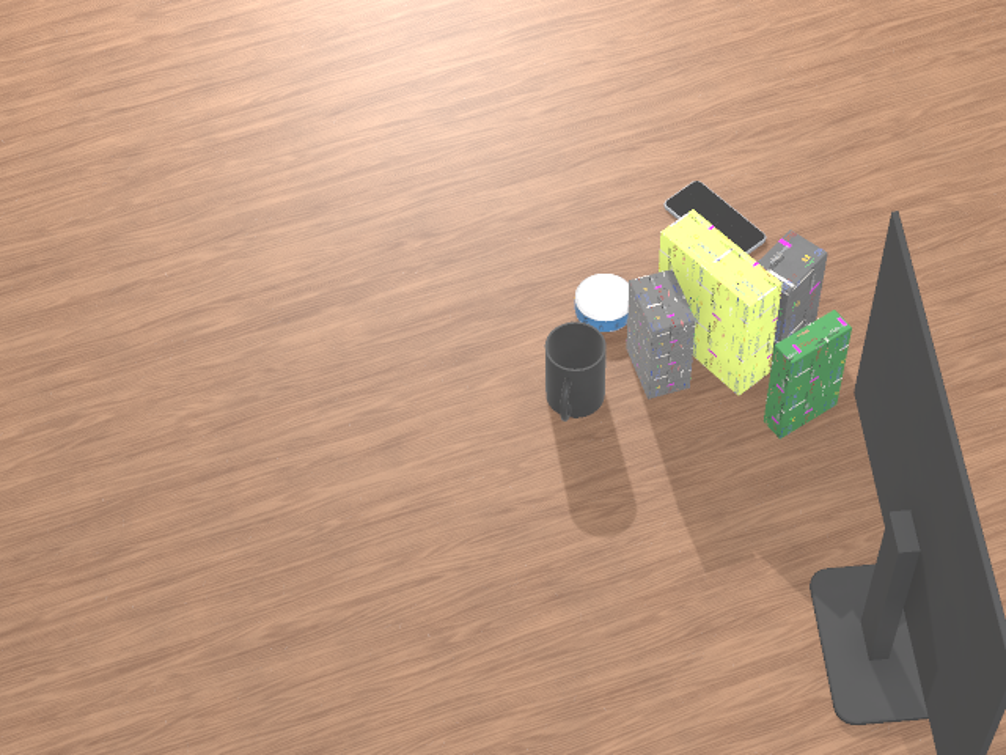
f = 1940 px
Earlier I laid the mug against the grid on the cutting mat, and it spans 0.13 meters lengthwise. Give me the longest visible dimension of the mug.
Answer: 0.13 meters.
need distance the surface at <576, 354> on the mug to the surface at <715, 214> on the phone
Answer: 0.35 meters.
